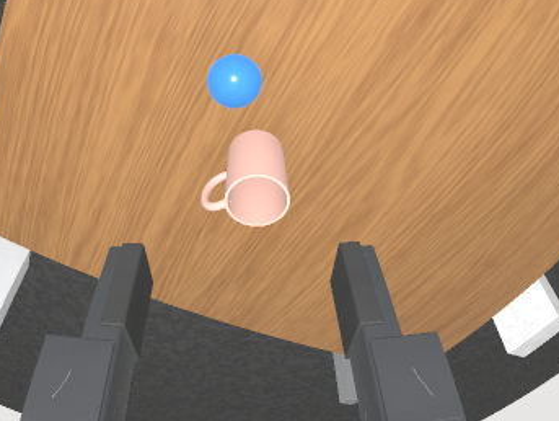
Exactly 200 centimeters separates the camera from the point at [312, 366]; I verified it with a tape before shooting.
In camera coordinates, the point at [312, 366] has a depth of 200 centimeters.
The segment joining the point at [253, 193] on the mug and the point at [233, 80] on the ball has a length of 12.8 centimeters.
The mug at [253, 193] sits 39.2 centimeters from the camera.
